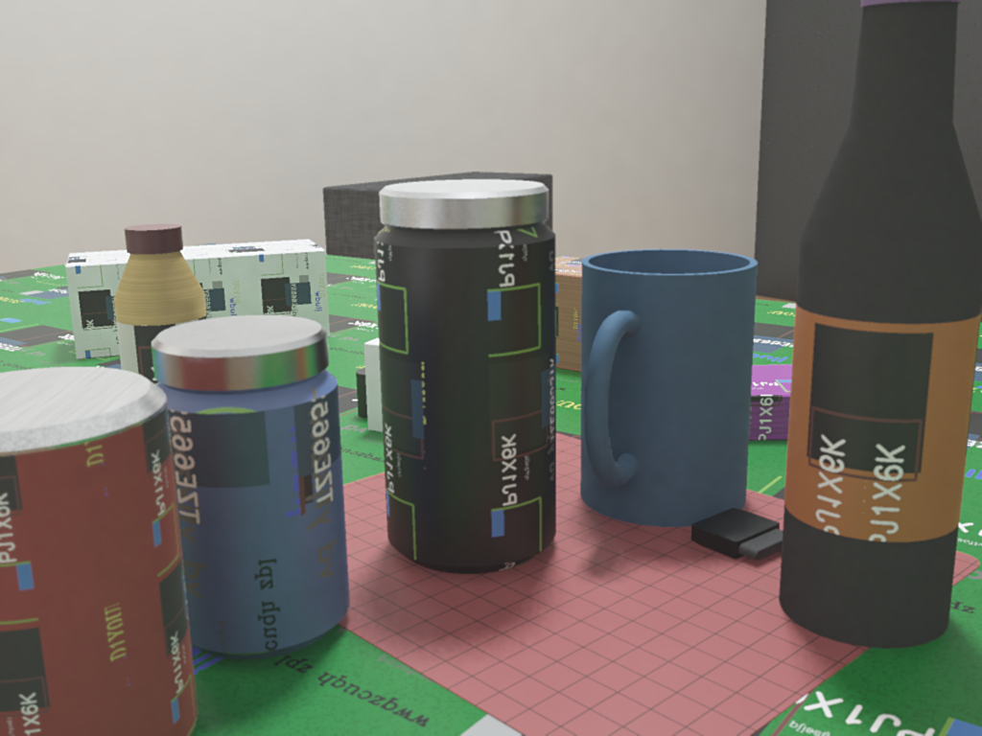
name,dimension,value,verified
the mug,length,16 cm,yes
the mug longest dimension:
16 cm
